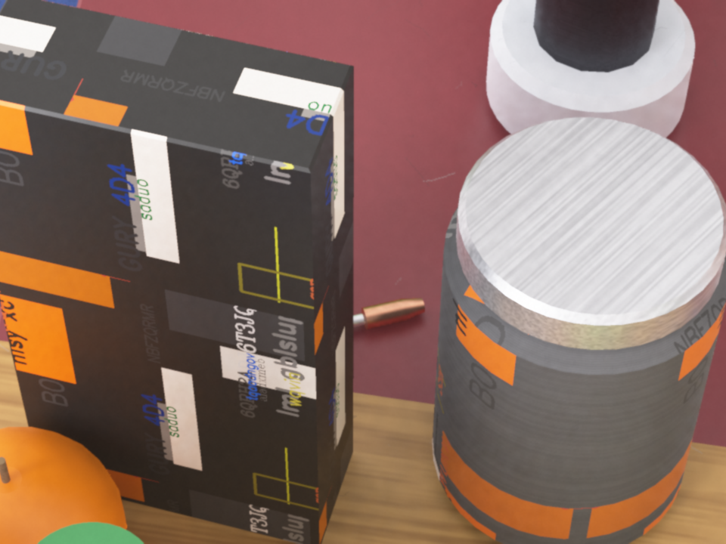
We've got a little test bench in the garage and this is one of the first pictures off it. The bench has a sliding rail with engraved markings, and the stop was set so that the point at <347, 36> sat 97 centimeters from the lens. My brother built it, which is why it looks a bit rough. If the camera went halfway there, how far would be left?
48.5 centimeters
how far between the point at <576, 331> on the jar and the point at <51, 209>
about 18.3 centimeters
